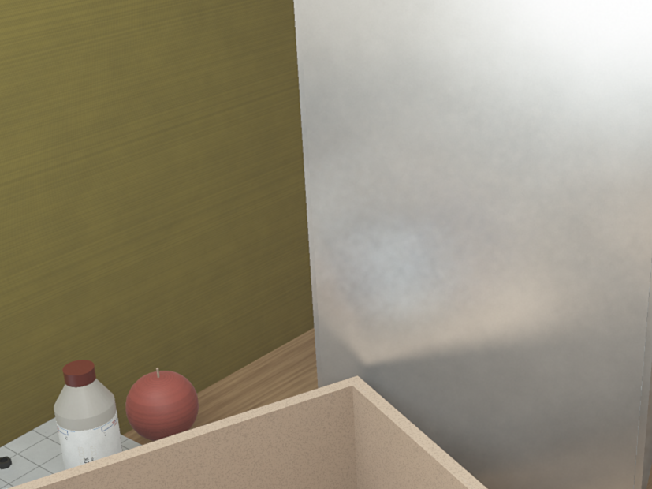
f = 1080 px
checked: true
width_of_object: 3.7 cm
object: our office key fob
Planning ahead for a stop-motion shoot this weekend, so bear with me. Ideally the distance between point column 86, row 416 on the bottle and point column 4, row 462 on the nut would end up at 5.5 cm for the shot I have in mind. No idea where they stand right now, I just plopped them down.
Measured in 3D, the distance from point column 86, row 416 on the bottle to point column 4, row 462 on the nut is 14.7 cm.
